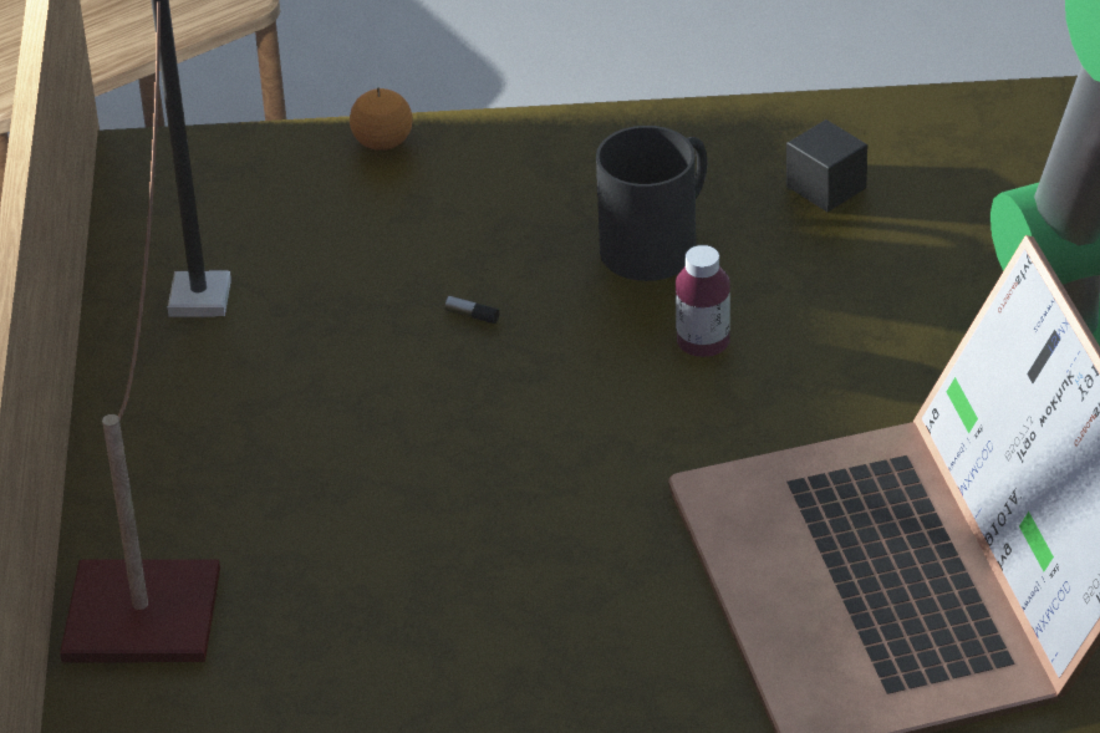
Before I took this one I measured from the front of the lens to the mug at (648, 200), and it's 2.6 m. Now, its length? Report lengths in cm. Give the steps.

Distance from the camera ~ 260.0 cm (your figure)
Edge pixels: (651, 126), (651, 280)
Size in the image = 280 - 126 = 154 px
Focal length ~ 3440 px
True size = distance from the camera * size in the image / focal length = 260.0 * 154 / 3440 = 11.6 cm
